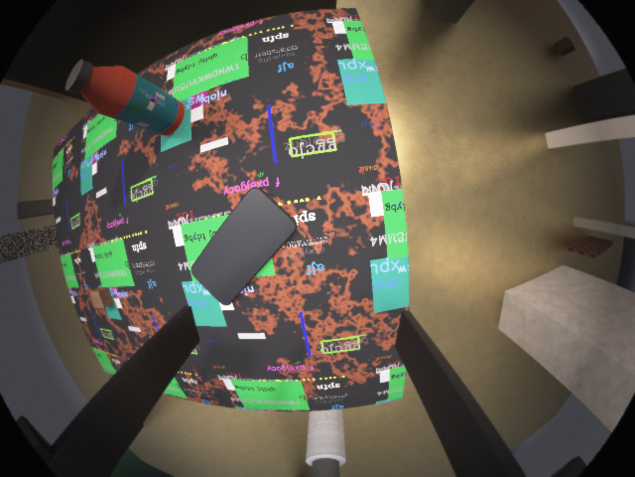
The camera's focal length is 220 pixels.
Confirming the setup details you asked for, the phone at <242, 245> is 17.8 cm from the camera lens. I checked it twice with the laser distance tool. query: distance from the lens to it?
It's 17.8 cm away.

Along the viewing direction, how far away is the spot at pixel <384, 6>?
51.2 cm from the camera.

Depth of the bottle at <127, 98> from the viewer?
That's 9.2 cm.

